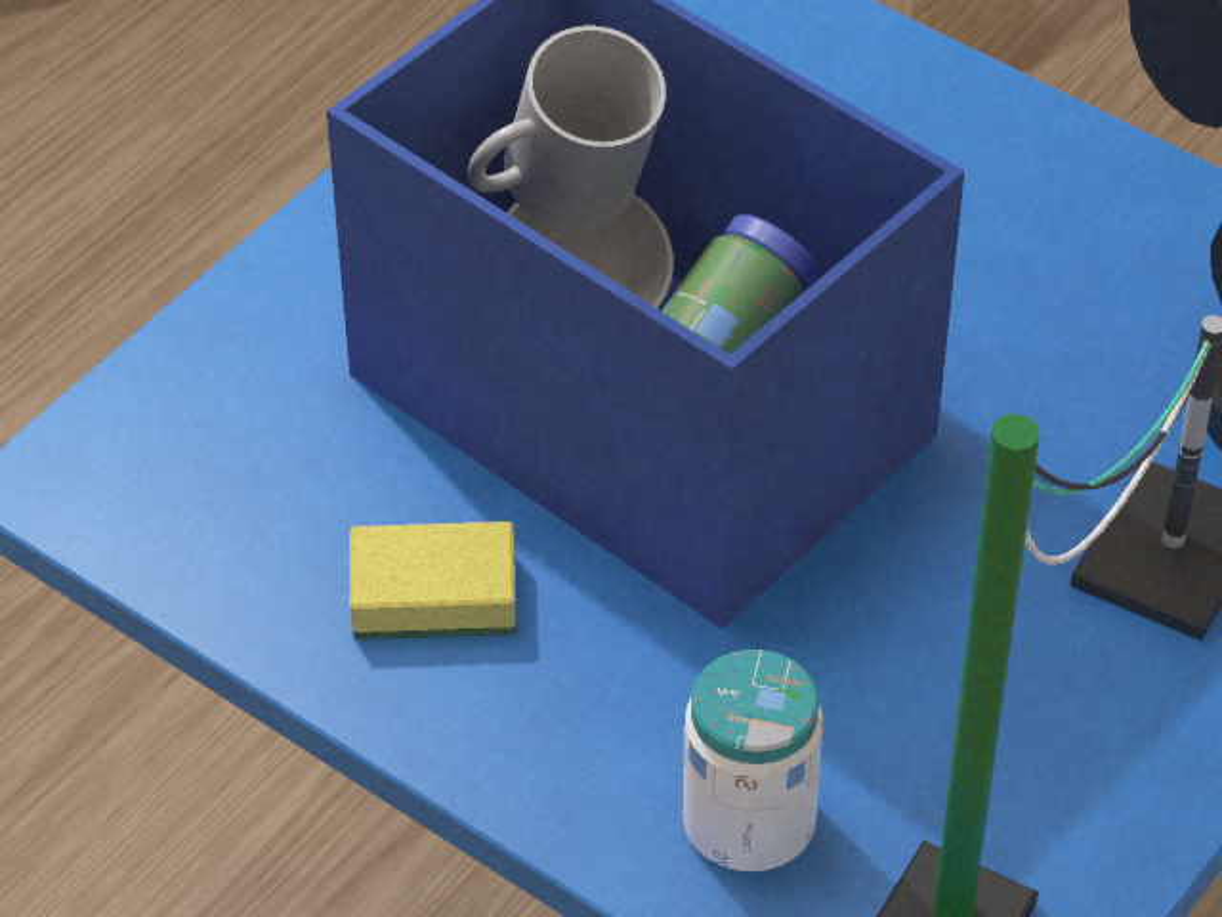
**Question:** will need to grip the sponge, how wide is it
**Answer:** about 0.07 m

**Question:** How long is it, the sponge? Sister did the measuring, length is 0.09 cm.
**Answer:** That 0.09 cm doesn't fit this picture. I'd estimate 0.09 m.

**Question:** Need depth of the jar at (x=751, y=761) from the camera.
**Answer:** about 1.76 m

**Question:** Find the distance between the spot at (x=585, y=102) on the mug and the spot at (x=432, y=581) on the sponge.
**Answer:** about 0.31 m

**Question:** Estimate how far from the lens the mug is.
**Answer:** about 2.02 m

